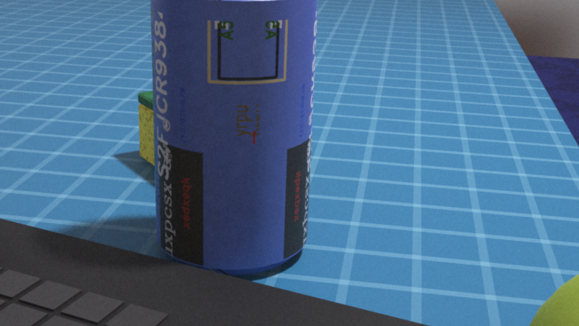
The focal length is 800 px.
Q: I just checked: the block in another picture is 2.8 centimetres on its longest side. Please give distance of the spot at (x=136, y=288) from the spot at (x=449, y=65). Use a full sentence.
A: In the real scene, the spot at (x=136, y=288) and the spot at (x=449, y=65) are separated by 49.4 centimetres, point to point.
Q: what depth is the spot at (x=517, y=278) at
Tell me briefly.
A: The depth of the spot at (x=517, y=278) is 34.8 centimetres.
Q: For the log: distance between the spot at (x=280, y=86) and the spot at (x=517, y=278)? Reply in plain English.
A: Straight-line distance, the spot at (x=280, y=86) to the spot at (x=517, y=278): 13.5 centimetres.
